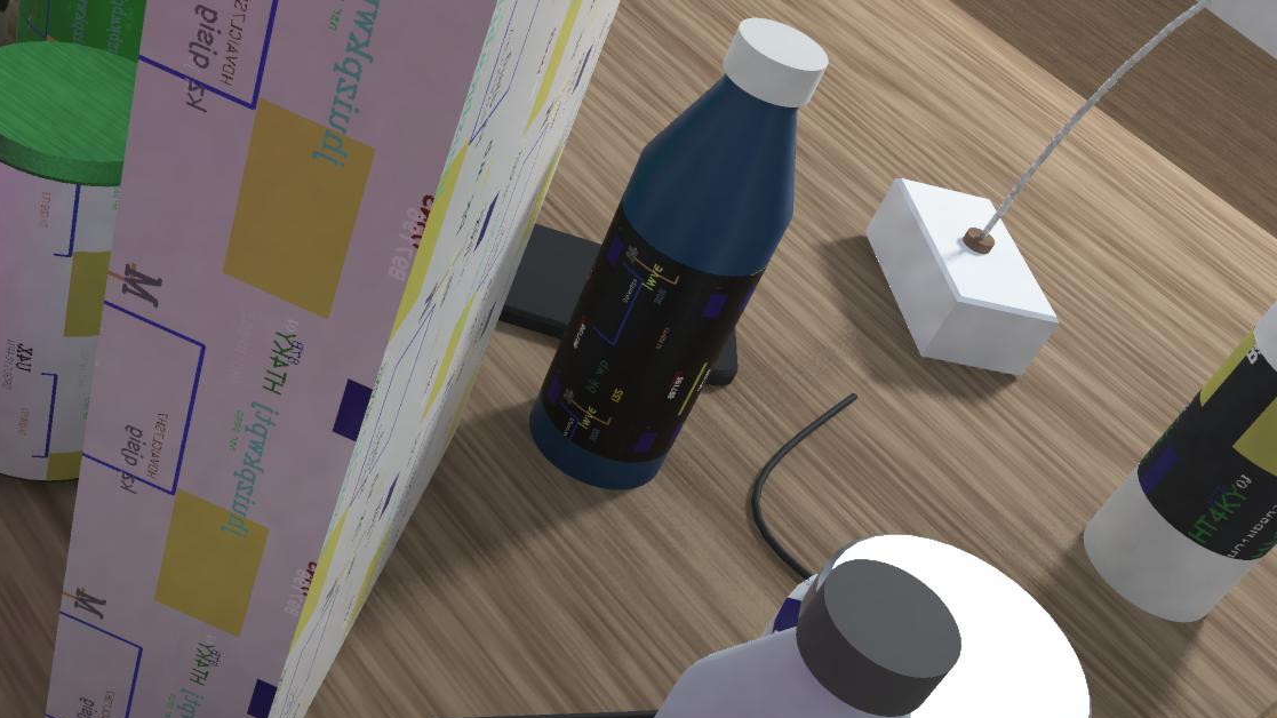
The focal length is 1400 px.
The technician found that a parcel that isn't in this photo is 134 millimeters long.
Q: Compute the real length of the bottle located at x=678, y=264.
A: 178 millimeters
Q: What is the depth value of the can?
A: 378 millimeters
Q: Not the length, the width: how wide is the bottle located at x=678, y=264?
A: 53 millimeters
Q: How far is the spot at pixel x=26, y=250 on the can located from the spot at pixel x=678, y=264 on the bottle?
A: 201 millimeters
